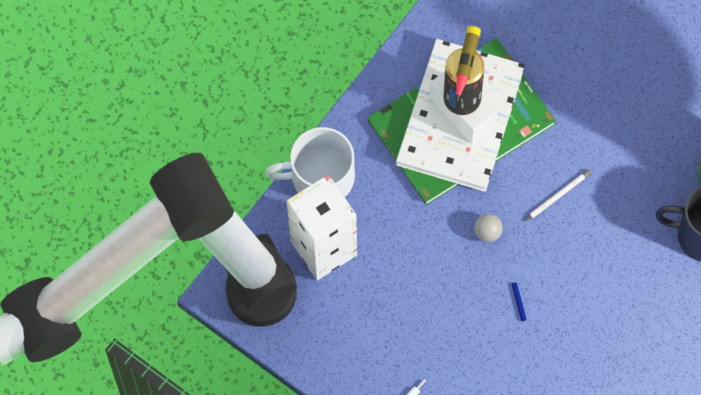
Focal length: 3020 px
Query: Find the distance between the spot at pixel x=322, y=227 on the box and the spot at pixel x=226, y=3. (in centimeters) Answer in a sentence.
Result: It's about 130 centimetres.
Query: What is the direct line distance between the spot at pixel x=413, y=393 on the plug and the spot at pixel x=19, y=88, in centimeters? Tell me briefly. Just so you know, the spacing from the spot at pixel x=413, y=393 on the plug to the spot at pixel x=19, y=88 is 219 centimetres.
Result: Straight line: 219 centimetres.
